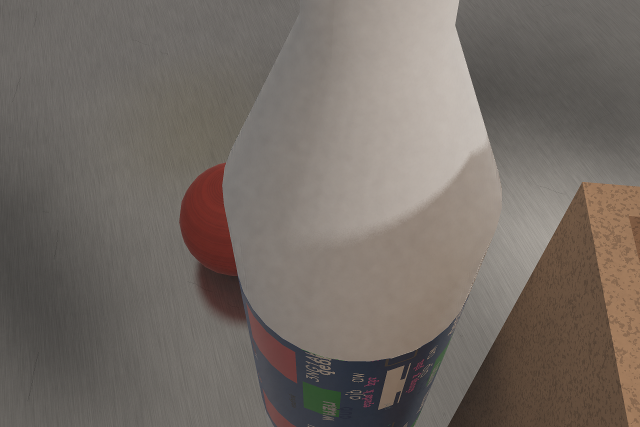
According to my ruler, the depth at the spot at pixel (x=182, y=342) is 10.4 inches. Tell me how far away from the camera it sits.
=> 10.4 inches
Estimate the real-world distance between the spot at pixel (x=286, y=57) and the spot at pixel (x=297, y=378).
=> 3.3 inches
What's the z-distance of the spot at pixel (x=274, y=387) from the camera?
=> 6.8 inches
